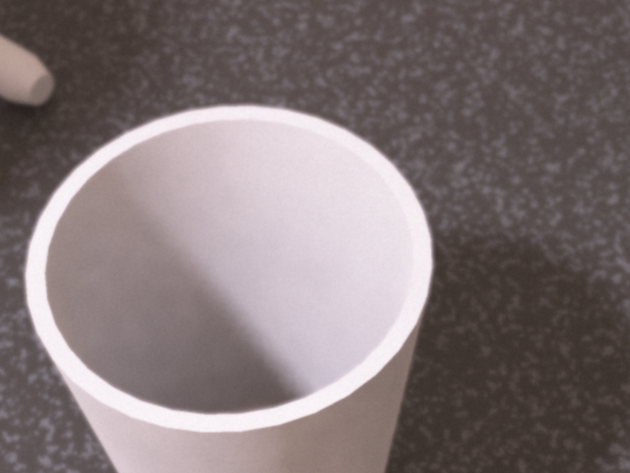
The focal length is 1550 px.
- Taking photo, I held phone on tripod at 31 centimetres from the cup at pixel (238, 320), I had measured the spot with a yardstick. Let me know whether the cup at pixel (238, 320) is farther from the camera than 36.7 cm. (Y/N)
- N
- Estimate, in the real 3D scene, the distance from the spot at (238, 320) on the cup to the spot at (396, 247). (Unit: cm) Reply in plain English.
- 5.5 cm
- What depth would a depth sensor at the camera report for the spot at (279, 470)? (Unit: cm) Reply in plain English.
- Depth: 25.1 cm.
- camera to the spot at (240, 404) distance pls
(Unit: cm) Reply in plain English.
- That's 32.9 cm.
